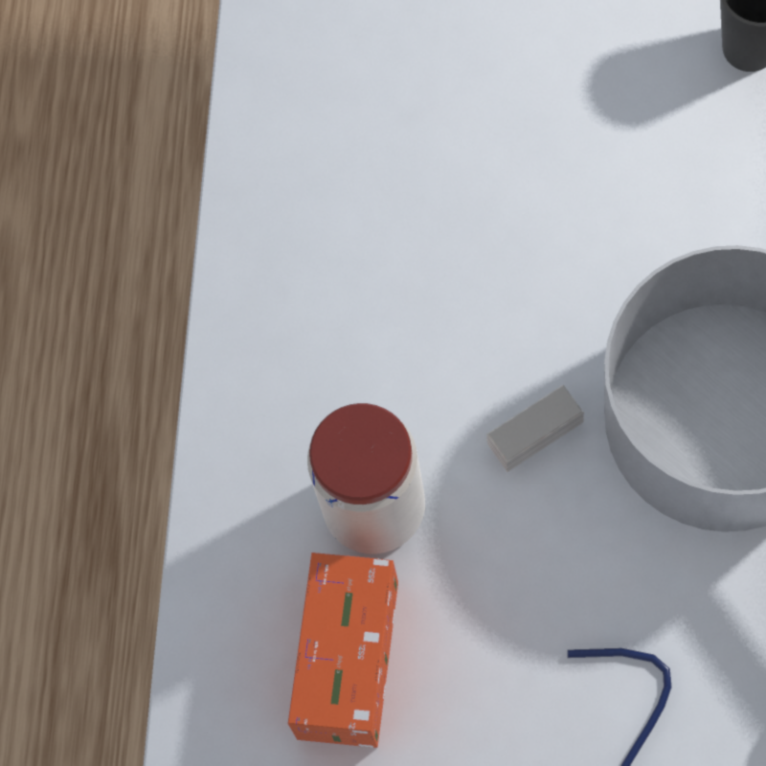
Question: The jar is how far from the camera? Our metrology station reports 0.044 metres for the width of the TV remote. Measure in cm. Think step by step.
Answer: True size ≈ 7.8 cm
Edge pixels: (316, 495), (418, 461)
Apparent size = sqrt((418 - 316)^2 + (495 - 461)^2) = 108 px
Focal length ≈ 2240 px
Depth = focal length * true size / apparent size = 2240 * 7.8 / 108 = 161.8 cm
